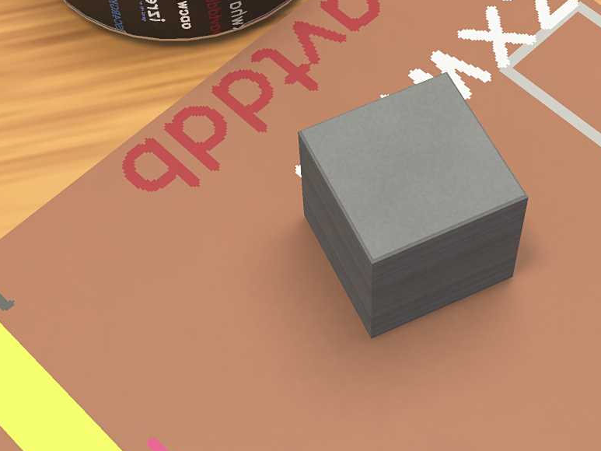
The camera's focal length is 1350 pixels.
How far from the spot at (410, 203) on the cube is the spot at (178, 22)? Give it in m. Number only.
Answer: 0.097
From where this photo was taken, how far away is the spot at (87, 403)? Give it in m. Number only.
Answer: 0.315
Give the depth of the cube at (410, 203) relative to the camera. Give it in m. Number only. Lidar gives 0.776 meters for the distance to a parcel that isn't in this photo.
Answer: 0.294
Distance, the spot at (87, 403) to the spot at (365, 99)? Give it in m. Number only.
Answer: 0.108
